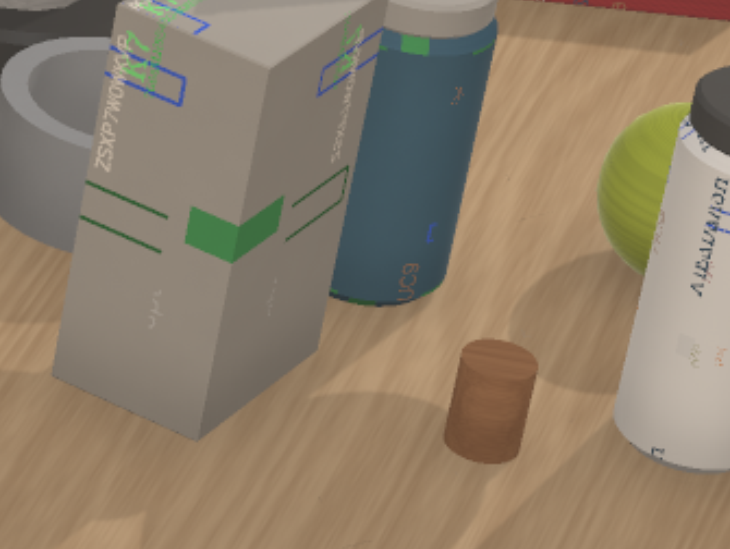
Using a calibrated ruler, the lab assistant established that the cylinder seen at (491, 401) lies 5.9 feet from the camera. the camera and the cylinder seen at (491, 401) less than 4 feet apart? no
